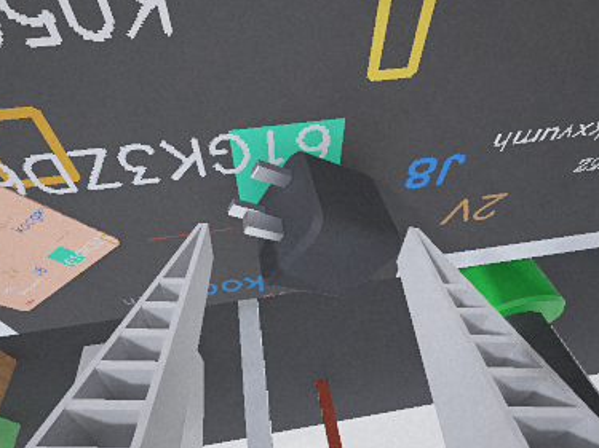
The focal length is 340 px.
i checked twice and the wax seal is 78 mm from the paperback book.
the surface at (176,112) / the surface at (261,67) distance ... 34 mm
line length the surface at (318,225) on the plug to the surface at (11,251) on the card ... 143 mm
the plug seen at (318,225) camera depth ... 112 mm
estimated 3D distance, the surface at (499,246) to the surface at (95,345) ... 1844 mm
